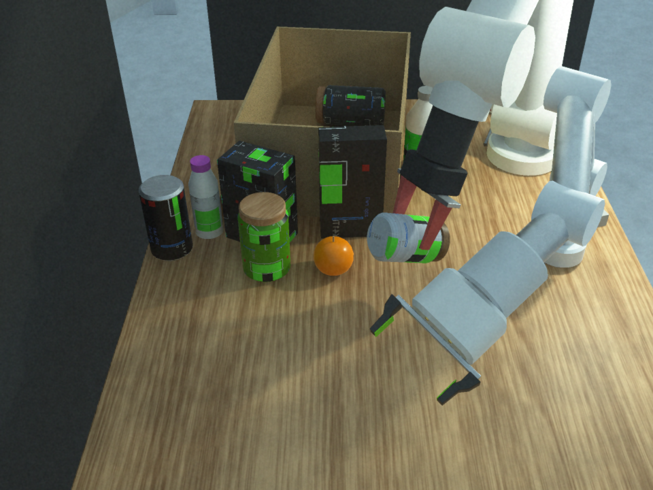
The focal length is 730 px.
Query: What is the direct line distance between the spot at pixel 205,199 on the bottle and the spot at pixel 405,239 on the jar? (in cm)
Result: roughly 34.7 cm
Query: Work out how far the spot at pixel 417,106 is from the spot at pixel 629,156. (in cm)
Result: roughly 198.9 cm
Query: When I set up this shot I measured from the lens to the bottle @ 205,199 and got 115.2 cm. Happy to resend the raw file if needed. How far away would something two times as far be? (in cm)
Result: 230.4 cm
